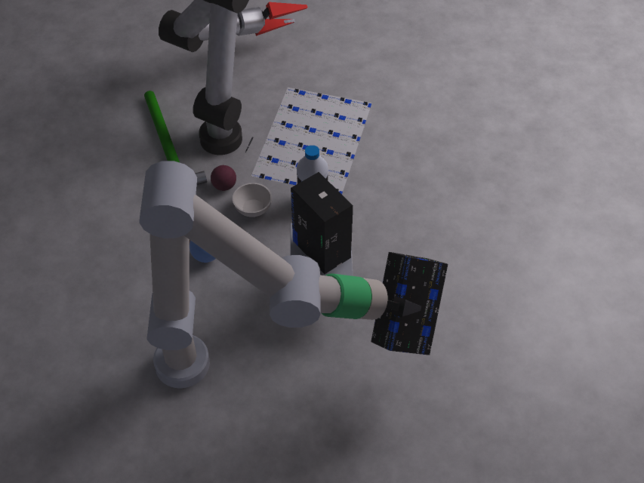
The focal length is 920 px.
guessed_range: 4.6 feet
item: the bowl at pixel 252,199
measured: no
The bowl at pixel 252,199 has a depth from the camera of 6.6 feet.
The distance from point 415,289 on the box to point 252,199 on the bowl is 1.8 feet.
